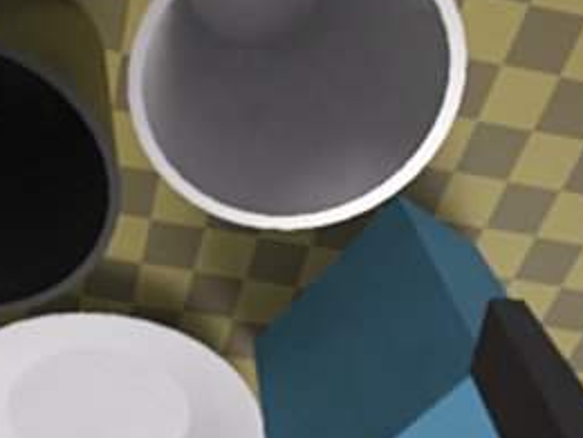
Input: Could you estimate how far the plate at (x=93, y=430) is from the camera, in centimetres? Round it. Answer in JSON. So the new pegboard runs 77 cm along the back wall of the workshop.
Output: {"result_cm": 36}
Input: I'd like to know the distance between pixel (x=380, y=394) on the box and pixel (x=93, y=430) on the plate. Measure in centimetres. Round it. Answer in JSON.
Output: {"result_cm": 18}
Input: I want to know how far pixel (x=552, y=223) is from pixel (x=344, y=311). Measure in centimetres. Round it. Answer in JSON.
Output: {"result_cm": 10}
